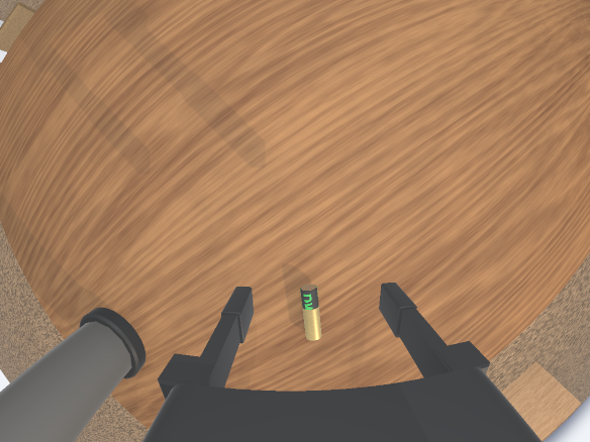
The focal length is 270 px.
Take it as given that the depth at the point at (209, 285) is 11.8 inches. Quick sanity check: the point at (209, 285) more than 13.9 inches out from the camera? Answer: No
